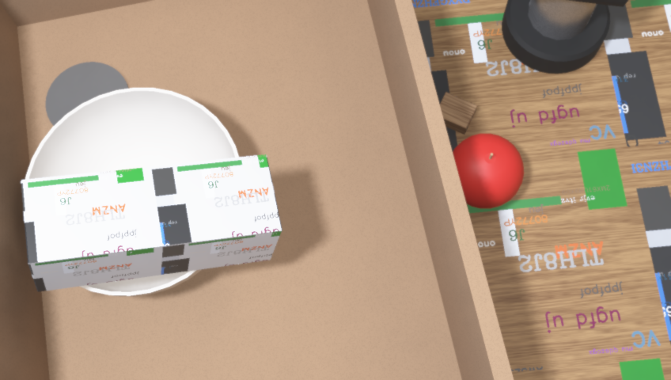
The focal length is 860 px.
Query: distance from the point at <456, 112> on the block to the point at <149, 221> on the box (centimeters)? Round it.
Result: 34cm.
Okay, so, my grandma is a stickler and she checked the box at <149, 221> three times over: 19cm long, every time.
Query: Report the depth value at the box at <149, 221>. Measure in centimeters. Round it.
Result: 66cm.
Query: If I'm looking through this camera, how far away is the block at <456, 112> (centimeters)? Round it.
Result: 85cm.
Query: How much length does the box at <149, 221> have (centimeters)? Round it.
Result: 19cm.
